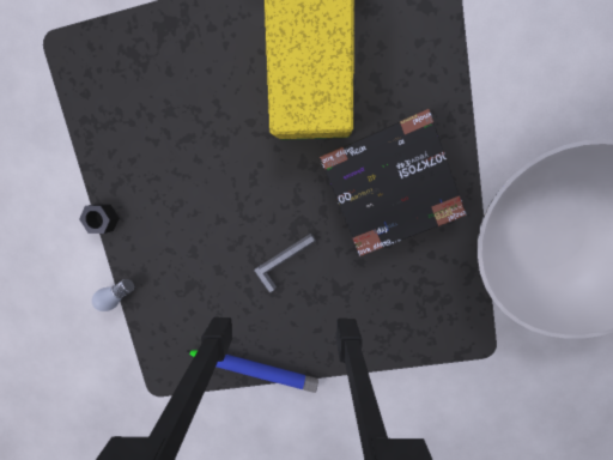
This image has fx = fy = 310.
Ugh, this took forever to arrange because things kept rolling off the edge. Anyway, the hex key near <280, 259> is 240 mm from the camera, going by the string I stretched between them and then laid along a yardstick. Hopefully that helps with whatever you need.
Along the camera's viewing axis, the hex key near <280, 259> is 240 mm out.
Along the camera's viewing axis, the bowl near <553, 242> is 223 mm out.
